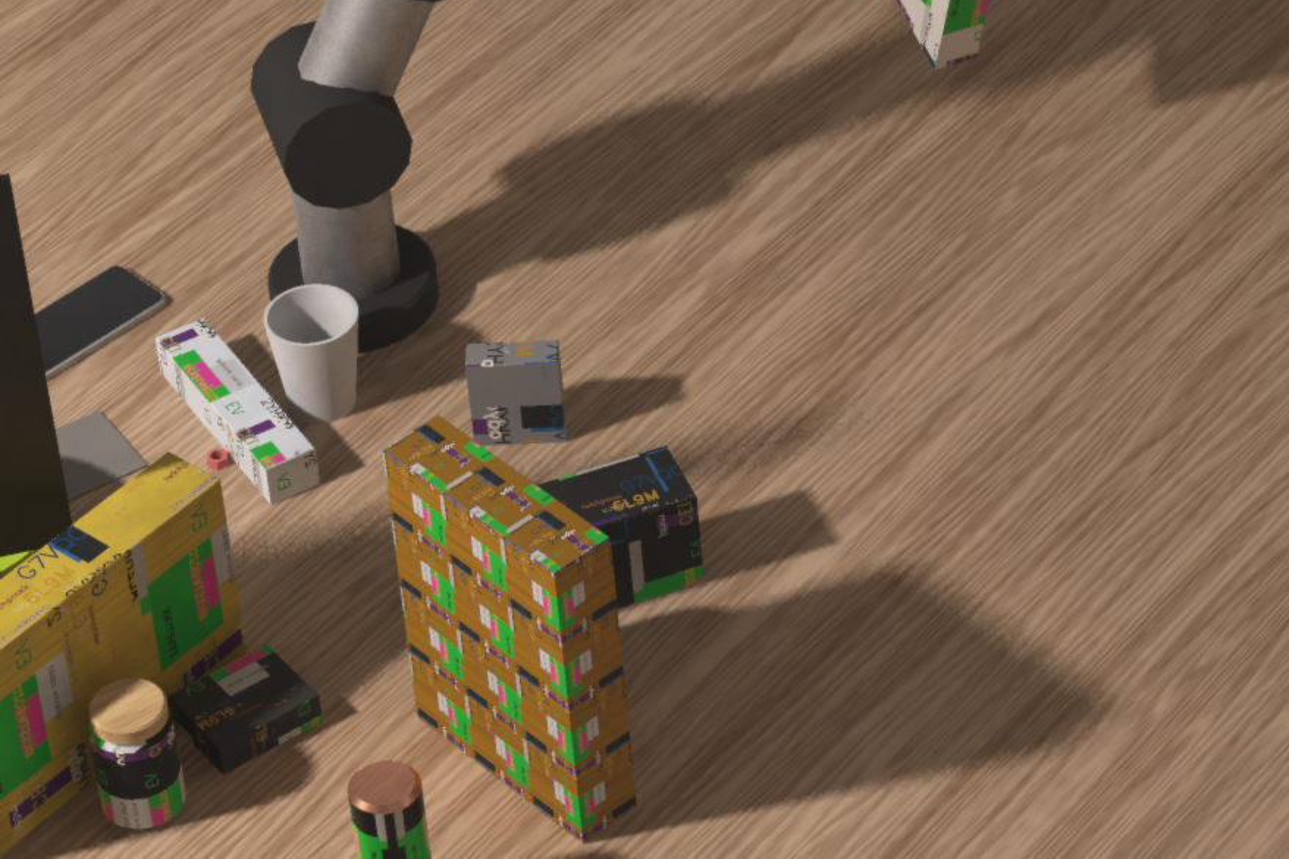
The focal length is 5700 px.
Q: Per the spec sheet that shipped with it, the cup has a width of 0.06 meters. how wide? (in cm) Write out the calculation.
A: Real size ≈ 6.0 cm (from the question)
No estimate is needed, so the answer is 6.0 cm.
